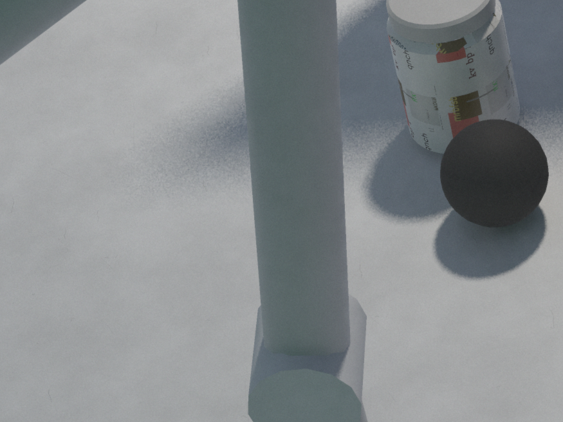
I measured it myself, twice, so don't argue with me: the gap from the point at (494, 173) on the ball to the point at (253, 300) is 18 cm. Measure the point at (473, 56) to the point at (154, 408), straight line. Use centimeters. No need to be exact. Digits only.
31
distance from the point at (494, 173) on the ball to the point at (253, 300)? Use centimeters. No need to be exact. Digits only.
18
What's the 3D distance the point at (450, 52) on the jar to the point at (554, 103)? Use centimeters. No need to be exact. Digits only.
12
